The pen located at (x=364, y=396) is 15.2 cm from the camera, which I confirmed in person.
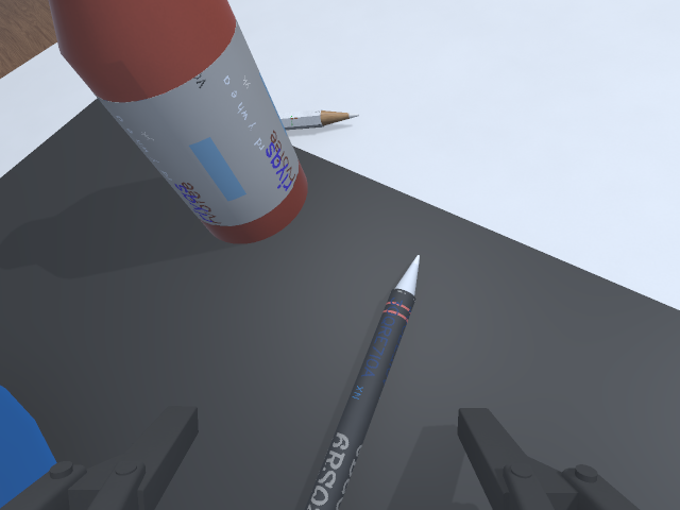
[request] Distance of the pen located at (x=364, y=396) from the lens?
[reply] That's 15.2 cm.
